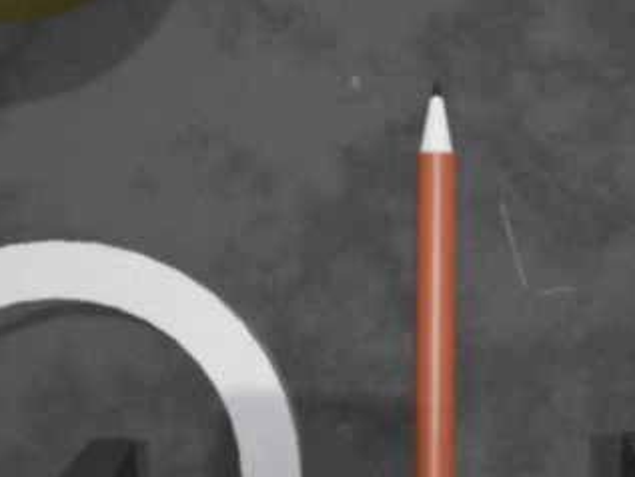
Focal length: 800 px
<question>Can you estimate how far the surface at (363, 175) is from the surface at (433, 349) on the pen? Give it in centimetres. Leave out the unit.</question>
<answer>4.6</answer>
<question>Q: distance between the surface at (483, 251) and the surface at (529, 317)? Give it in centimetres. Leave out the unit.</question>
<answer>1.9</answer>
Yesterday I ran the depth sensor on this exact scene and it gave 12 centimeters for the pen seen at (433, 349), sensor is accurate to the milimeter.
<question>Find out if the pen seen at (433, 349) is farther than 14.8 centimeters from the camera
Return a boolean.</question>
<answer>False</answer>
